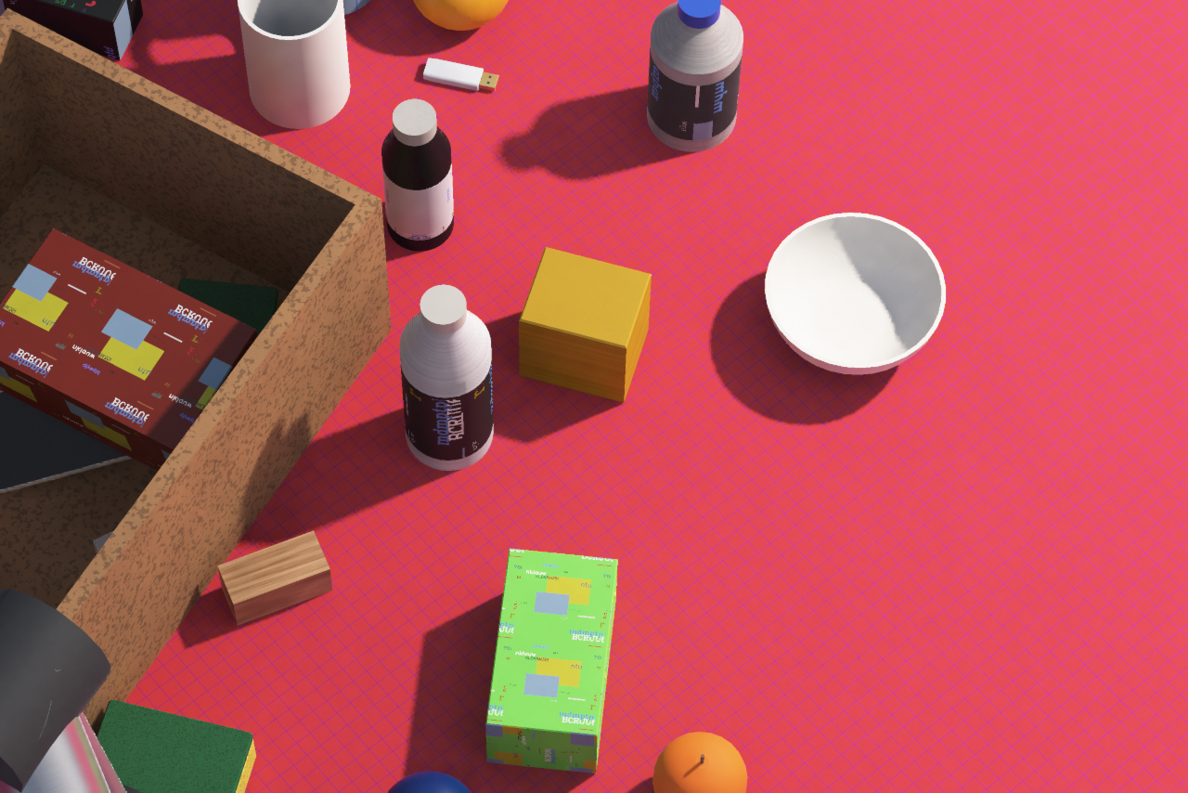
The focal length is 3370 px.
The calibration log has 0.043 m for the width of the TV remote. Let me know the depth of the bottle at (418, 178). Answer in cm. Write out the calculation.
Physical size ≈ 4.7 cm
Endpoints: (384, 177), (451, 173)
Apparent size = sqrt((451 - 384)^2 + (177 - 173)^2) = 67 px
Distance from the camera = focal length * physical size / apparent size = 3370 * 4.7 / 67 = 236.4 cm
